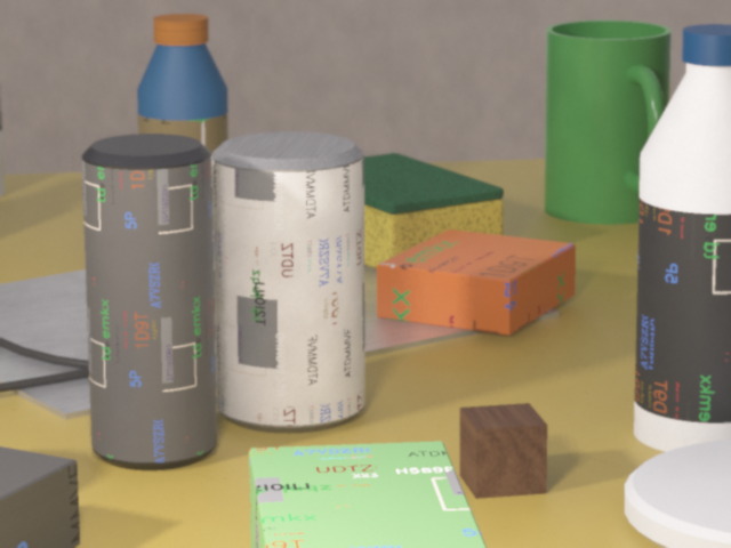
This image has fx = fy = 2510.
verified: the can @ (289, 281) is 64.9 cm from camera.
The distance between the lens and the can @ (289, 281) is 64.9 cm.
